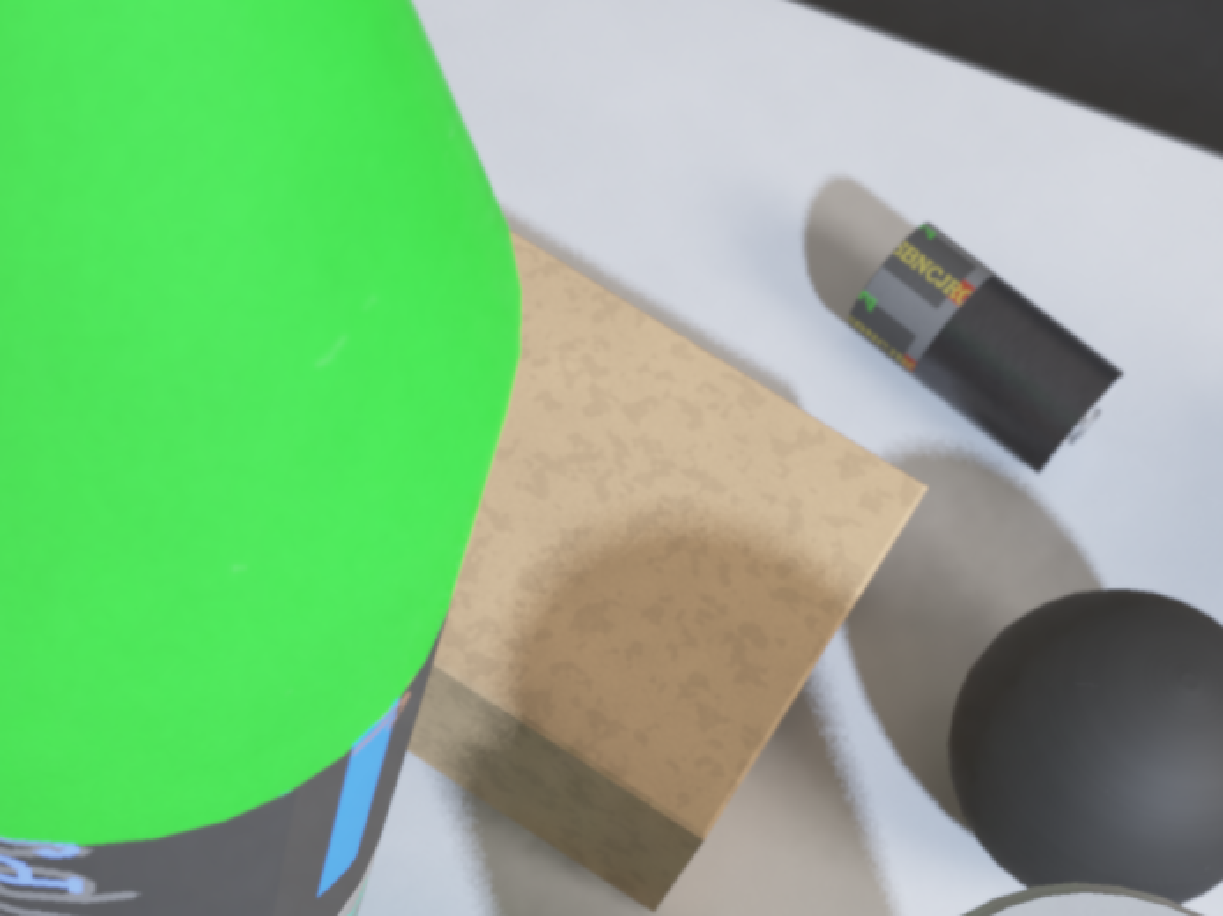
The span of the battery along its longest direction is 52 mm.
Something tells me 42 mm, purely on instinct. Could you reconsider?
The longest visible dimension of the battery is 52 mm.
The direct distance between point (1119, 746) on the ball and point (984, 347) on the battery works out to 102 mm.
